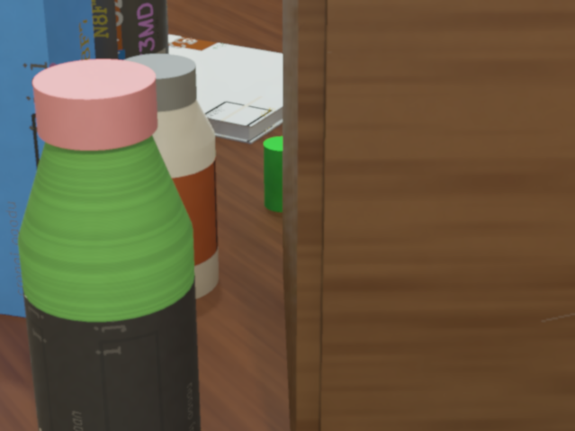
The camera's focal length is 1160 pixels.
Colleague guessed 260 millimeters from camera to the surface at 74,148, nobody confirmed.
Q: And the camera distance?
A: Approximately 280 millimeters
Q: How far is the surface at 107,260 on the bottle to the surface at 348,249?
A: Approximately 59 millimeters
